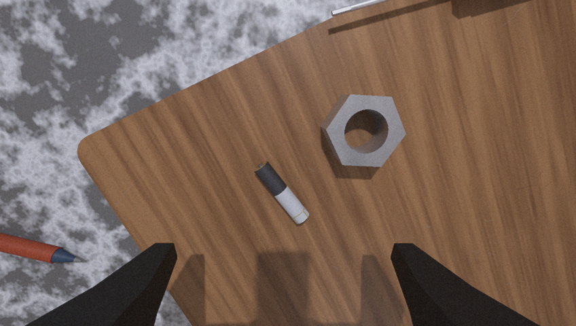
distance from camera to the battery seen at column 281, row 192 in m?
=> 0.163 metres
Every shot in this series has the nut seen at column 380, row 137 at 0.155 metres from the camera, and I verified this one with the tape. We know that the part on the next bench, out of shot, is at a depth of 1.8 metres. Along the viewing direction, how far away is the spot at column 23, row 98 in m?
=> 0.156 metres
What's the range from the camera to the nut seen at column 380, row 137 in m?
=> 0.155 metres
